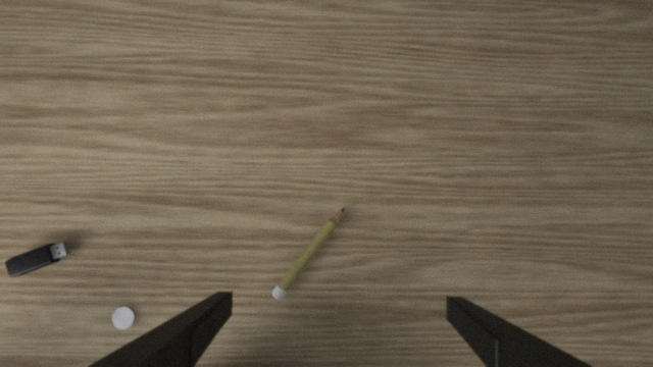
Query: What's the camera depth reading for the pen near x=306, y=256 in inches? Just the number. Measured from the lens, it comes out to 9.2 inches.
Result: 9.2
